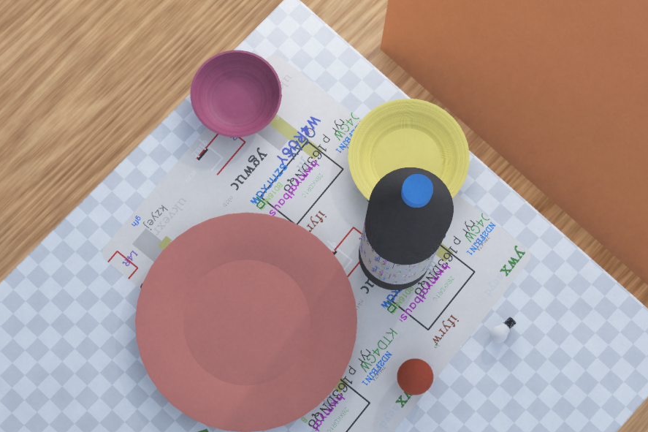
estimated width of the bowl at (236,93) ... 11 cm
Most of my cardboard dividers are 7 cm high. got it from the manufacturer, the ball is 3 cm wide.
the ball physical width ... 3 cm
